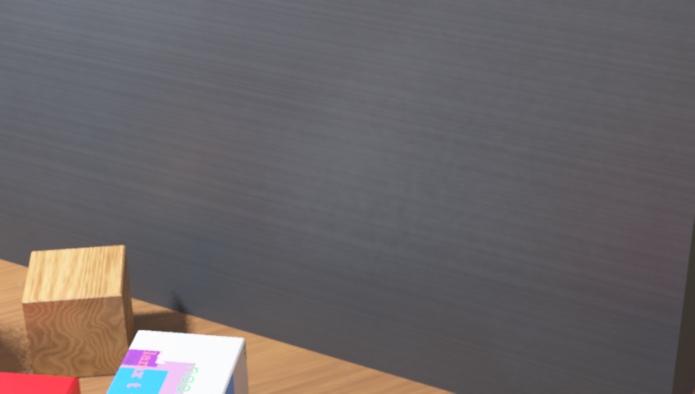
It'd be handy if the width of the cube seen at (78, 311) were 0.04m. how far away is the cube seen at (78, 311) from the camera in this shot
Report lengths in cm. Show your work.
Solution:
Physical size ≈ 4.8 cm
Endpoints: (24, 316), (131, 309)
Apparent size = √((131 - 24)² + (316 - 309)²) = 107 px
Focal length ≈ 1300 px
Distance = focal length · physical size / apparent size = 1300 · 4.8 / 107 = 58.3 cm
